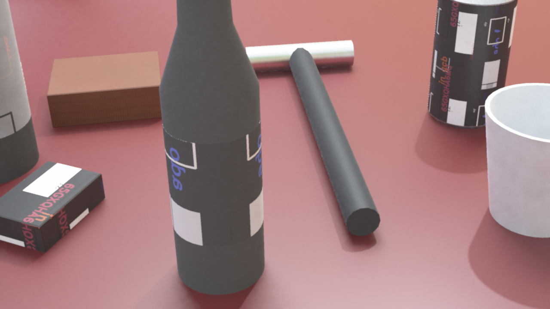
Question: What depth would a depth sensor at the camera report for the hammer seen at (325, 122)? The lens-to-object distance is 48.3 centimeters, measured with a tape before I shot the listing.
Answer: It's 48.3 centimeters.

